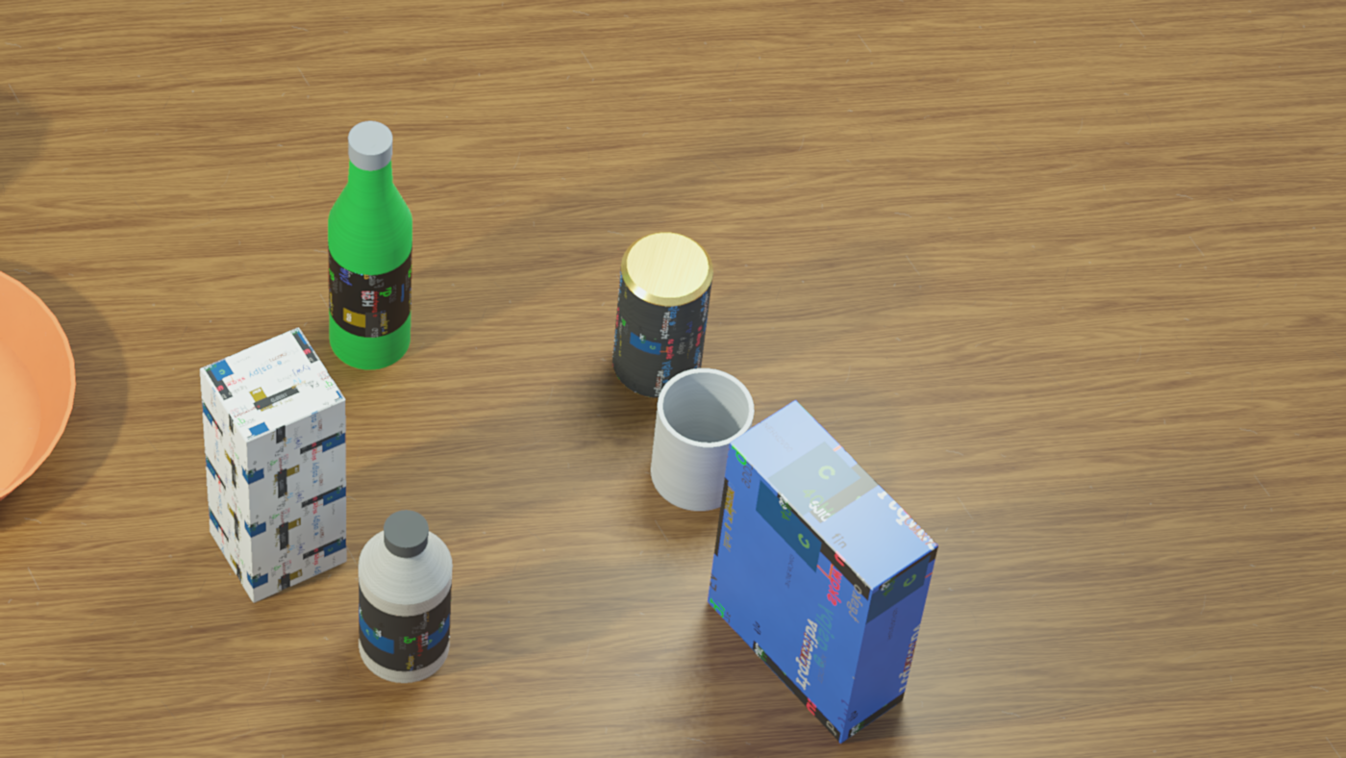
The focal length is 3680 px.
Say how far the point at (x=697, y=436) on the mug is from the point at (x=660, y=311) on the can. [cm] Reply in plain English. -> 12 centimeters or so.
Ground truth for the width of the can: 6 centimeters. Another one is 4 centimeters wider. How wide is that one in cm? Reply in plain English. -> Going by the figure you gave, it's 10 centimeters.
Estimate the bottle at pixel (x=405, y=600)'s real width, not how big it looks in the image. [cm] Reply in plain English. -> 6 centimeters
